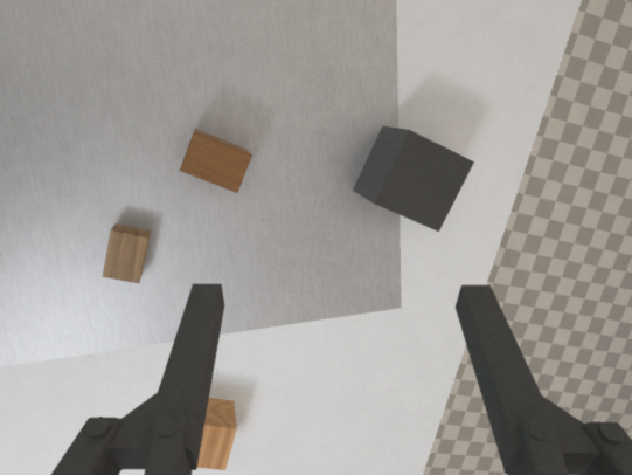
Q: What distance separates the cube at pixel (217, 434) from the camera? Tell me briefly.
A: That's 41.2 centimetres.
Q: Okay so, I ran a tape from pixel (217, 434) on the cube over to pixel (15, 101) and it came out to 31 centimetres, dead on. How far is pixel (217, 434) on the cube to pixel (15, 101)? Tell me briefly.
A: Based on your figure, 31 centimetres.
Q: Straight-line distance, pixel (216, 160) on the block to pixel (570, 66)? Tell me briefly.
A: Straight line: 137.4 centimetres.
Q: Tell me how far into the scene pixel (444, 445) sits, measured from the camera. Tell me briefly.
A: The depth is 167.7 centimetres.
